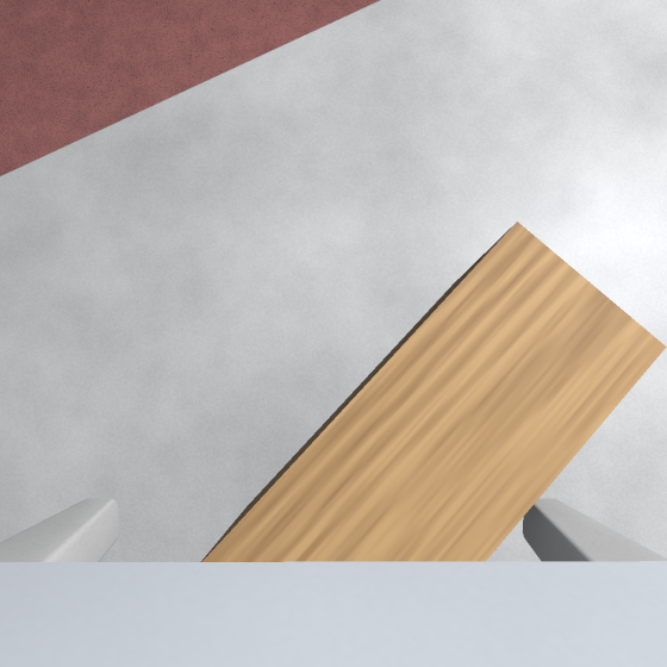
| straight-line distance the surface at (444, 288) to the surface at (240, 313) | 7.5 cm |
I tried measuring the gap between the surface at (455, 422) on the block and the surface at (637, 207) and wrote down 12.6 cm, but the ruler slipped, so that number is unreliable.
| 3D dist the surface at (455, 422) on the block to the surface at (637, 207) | 12.7 cm |
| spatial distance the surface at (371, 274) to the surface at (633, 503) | 11.8 cm |
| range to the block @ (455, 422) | 9.4 cm |
